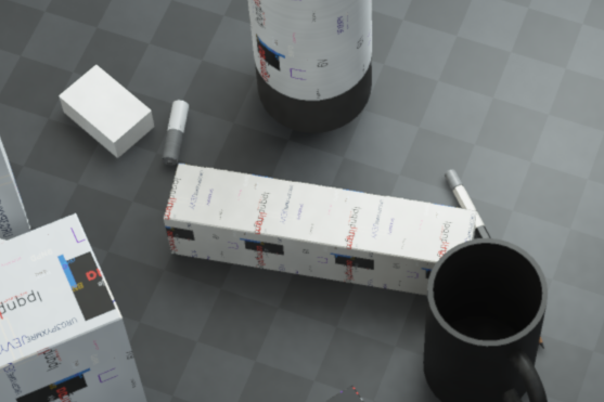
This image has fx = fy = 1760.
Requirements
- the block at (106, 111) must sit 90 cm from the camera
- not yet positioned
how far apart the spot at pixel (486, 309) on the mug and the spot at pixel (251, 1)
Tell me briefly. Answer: Roughly 23.6 cm.
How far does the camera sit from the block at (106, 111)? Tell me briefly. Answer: Roughly 115 cm.
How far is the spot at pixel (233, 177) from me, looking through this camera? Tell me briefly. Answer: Around 109.1 cm.
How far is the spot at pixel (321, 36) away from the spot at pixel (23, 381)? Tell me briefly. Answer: My estimate is 29.4 cm.
